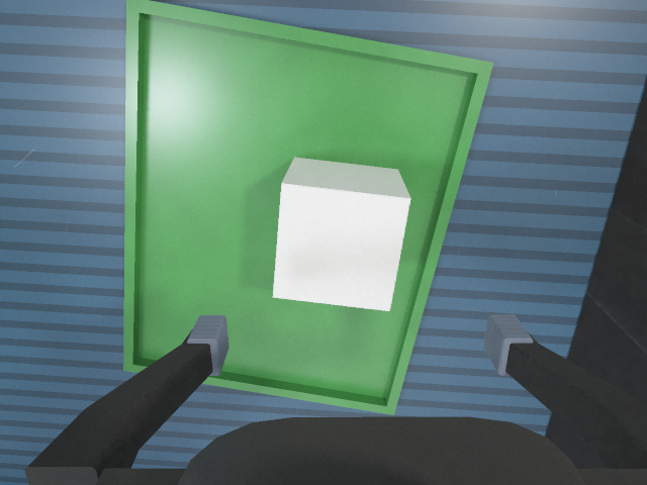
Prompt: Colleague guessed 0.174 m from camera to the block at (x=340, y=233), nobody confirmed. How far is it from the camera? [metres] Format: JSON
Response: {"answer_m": 0.204}

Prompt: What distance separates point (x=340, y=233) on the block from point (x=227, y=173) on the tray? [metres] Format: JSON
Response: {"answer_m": 0.083}

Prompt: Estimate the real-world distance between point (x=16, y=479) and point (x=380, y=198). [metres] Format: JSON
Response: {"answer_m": 0.351}

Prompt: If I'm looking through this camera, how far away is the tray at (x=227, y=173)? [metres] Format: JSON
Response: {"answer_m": 0.252}

